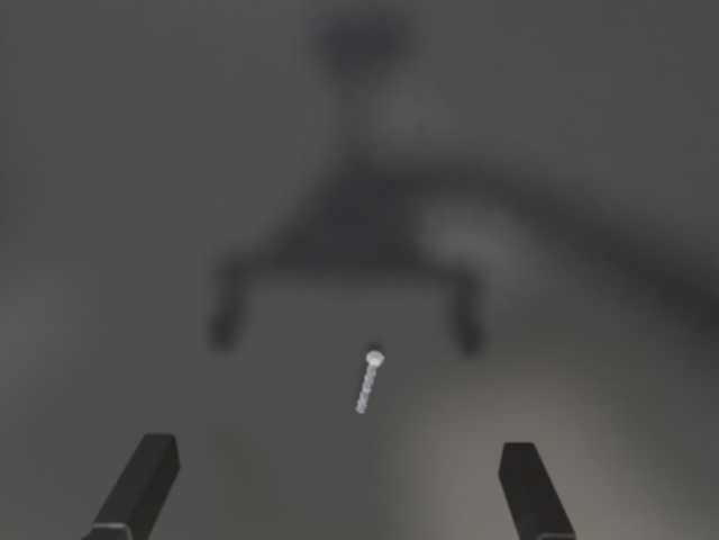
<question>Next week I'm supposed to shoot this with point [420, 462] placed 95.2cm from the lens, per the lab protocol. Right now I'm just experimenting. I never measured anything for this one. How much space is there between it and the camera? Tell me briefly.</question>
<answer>Maybe 17.1cm.</answer>
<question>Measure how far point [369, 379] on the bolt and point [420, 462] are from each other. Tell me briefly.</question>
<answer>Roughly 4.6cm in a straight line.</answer>
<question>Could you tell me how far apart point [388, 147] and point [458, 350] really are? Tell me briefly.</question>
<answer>About 6.9cm apart.</answer>
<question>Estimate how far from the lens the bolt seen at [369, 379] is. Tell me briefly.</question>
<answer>Somewhere near 15cm.</answer>
